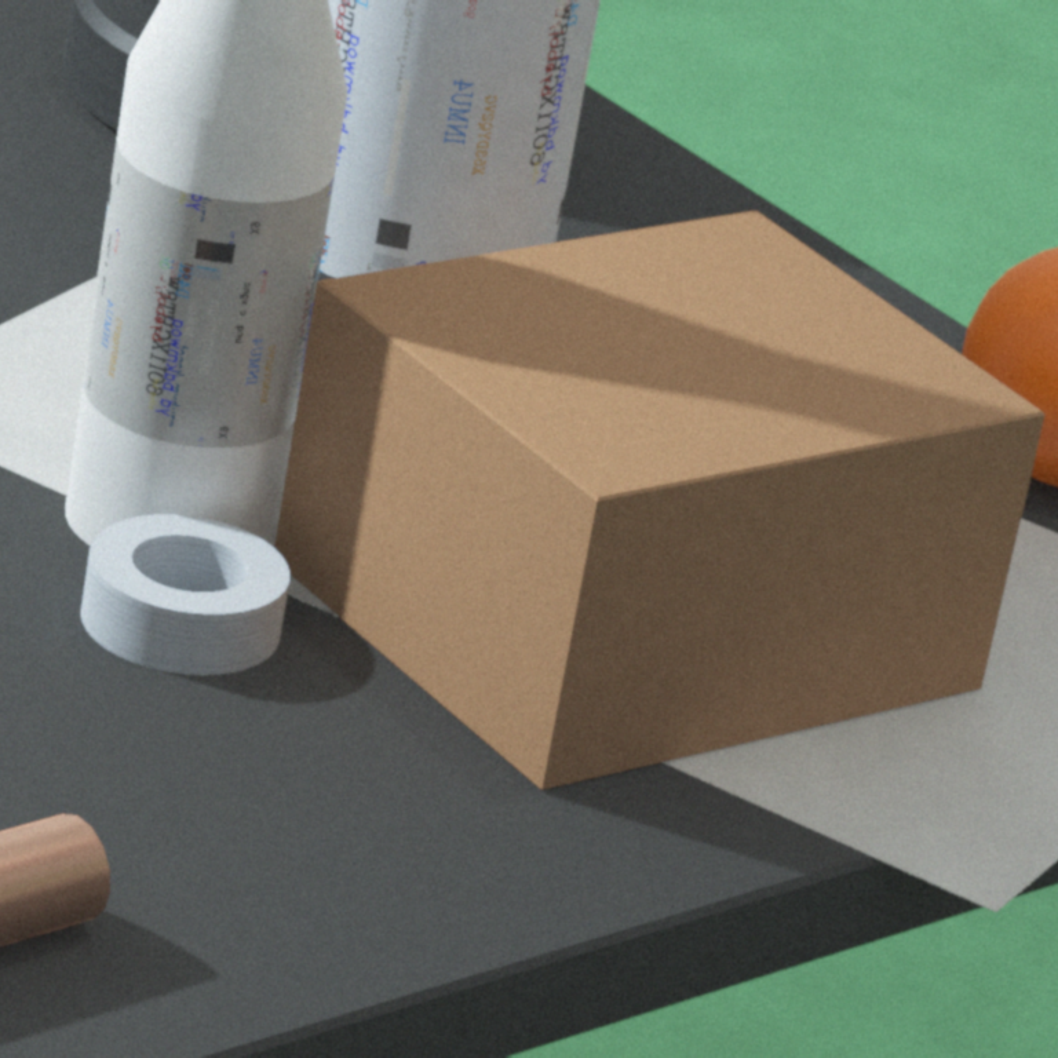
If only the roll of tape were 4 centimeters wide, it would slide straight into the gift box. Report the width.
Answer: 5 centimeters
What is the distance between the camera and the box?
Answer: 144 centimeters
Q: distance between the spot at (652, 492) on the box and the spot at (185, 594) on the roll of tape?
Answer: 14 centimeters
